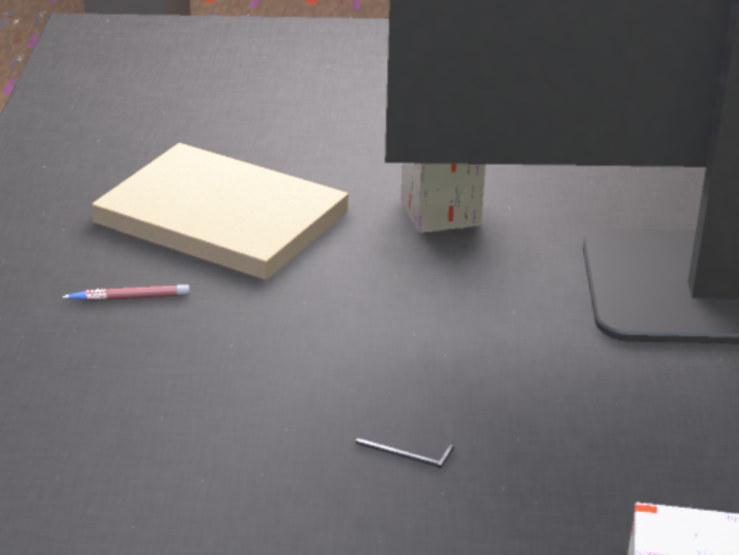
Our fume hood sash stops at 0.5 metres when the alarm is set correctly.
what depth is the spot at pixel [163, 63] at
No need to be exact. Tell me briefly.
Estimated at 1.8 metres.

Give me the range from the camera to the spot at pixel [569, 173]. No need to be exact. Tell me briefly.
Around 1.6 metres.

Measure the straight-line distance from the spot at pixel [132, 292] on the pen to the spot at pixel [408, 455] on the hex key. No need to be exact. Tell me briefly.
roughly 0.3 metres

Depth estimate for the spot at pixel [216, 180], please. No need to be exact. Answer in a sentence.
I'd estimate 1.6 metres.

